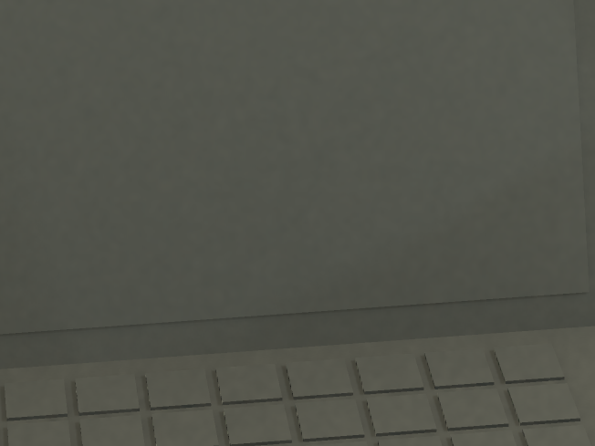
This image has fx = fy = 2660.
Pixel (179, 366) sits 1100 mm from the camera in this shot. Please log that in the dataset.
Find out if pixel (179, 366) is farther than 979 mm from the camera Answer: yep
